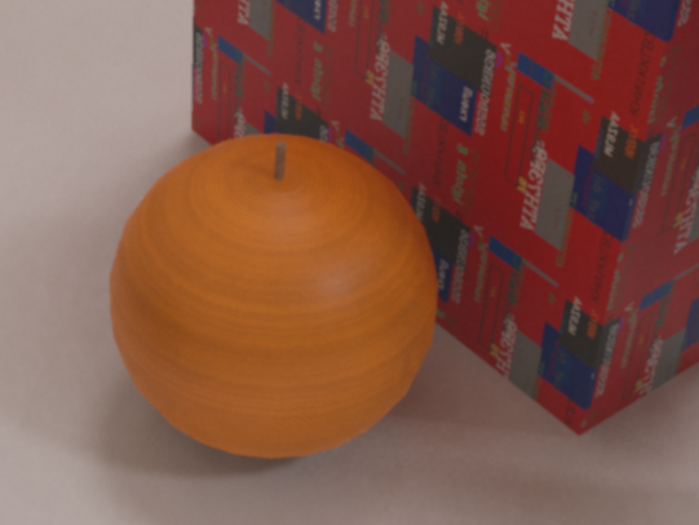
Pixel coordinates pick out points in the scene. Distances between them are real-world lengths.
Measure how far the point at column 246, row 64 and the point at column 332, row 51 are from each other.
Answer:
About 44 millimetres
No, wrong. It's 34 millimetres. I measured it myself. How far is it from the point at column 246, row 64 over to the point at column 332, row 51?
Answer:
34 millimetres
